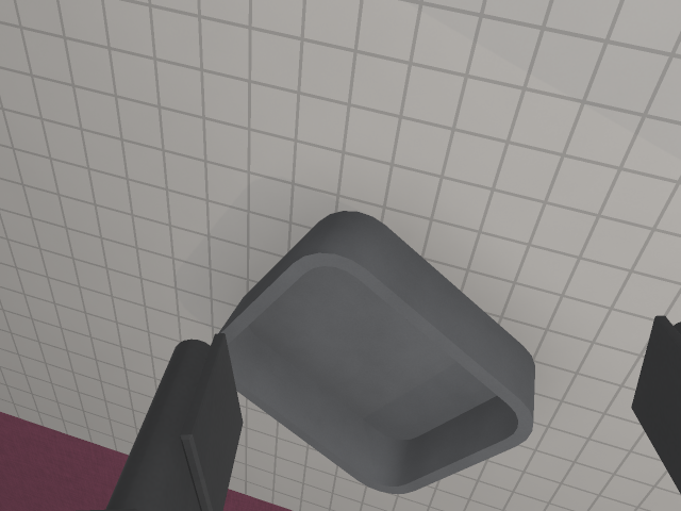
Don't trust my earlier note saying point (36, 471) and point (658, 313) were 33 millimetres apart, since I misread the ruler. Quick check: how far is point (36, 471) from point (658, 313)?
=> 2438 millimetres
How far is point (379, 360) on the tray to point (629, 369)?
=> 123 millimetres
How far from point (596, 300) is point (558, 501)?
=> 153 millimetres
